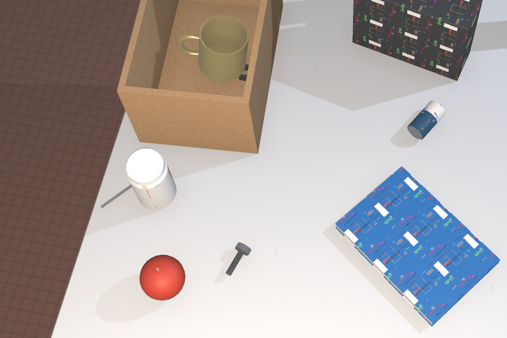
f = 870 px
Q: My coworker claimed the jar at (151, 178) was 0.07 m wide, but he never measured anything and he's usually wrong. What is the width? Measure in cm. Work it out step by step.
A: Depth ≈ 132.7 cm
Edges: (133, 187), (169, 169)
Size in the image = √((169 - 133)² + (187 - 169)²) = 40 px
Physical size = depth · size in the image / focal length = 132.7 · 40 / 870 = 6.1 cm
